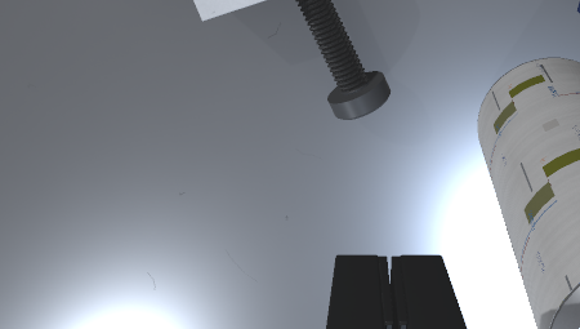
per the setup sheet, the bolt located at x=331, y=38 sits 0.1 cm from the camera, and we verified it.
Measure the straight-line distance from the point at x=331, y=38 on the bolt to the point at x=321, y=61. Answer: 2.3 cm
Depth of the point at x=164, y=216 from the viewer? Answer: 33 cm
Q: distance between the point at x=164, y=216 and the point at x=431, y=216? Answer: 11.1 cm
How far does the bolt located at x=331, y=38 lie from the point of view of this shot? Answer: It looks closer to 27 cm, so I'd double-check that 0.1 cm.
